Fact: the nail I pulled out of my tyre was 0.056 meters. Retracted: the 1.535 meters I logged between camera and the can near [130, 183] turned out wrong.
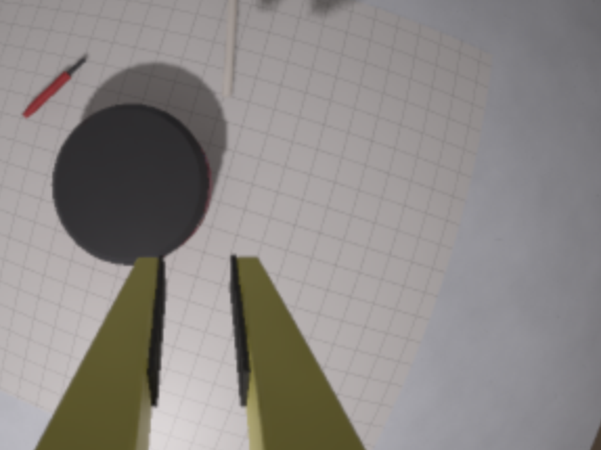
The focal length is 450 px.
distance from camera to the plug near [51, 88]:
0.228 meters
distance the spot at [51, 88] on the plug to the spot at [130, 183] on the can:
0.089 meters
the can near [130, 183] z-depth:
0.21 meters
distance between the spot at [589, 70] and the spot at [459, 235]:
0.173 meters
